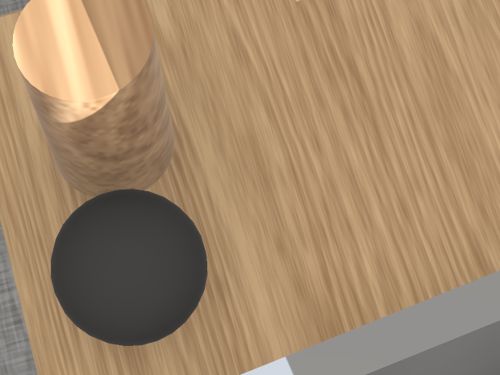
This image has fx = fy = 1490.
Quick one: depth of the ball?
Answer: 0.386 metres
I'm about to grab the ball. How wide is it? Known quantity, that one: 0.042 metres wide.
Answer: 0.042 metres
